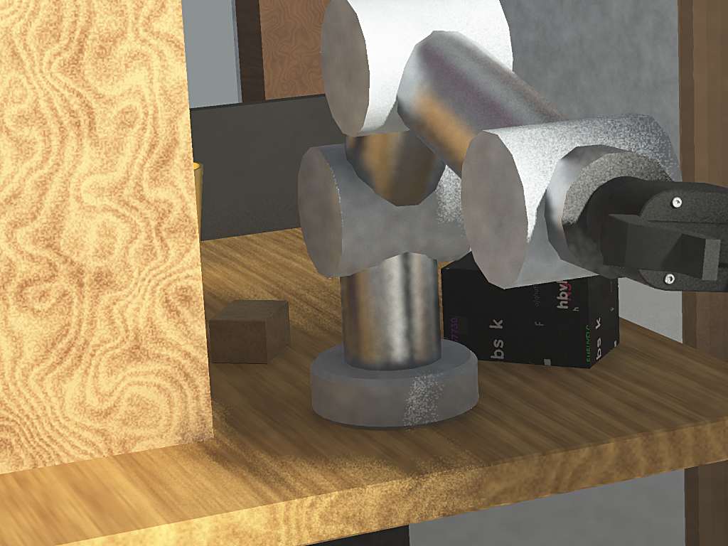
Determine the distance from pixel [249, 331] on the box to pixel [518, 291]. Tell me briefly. Around 20.3 centimeters, point to point.
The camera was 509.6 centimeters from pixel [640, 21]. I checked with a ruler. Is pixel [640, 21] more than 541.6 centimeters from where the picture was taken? no
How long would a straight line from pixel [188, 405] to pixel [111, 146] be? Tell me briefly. 17.8 centimeters
